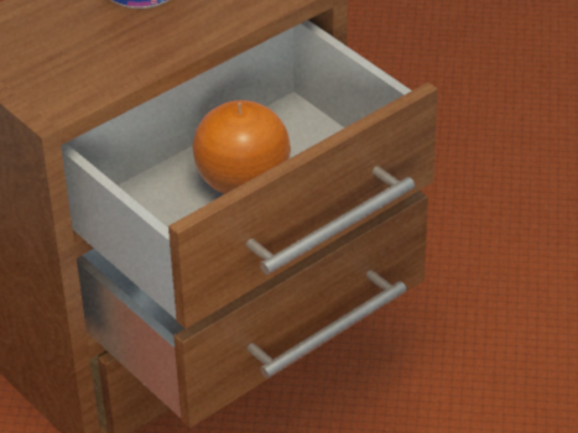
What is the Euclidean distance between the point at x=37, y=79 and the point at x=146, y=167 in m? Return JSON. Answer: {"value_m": 0.14}
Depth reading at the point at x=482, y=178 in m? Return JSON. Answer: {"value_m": 1.95}
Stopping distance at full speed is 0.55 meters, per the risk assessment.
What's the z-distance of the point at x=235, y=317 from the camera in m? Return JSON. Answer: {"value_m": 1.48}
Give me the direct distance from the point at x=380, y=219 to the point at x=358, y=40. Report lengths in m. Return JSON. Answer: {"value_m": 0.63}
